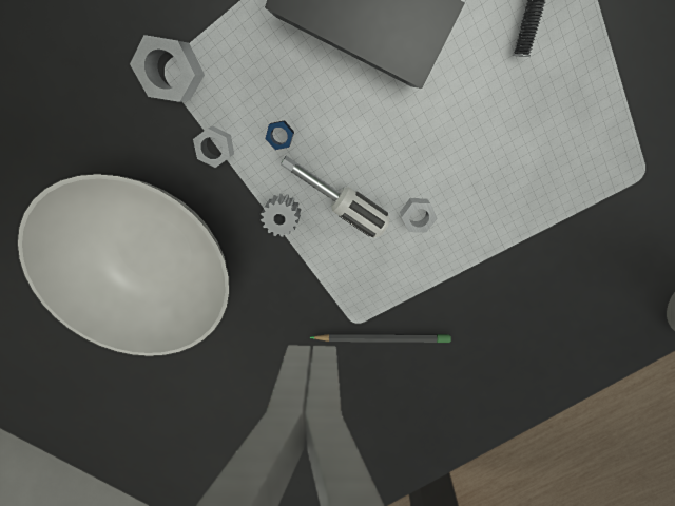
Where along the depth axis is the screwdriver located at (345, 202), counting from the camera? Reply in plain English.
Maybe 29 centimeters.
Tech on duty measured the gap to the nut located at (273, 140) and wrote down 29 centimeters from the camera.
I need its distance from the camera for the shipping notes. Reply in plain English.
I'll go with the given 29 centimeters.
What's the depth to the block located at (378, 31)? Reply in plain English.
The depth is 22.7 centimeters.
